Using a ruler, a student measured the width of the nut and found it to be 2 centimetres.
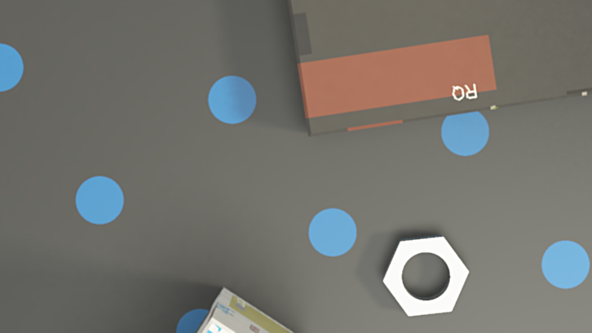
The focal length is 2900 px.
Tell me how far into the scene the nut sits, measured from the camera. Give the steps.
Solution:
Real size ~ 2.0 cm (given)
Edges: (395, 296), (455, 253)
Size in pixels = sqrt((455 - 395)**2 + (296 - 253)**2) = 74 px
Depth = focal length * real size / size in pixels = 2900 * 2.0 / 74 = 78.4 cm
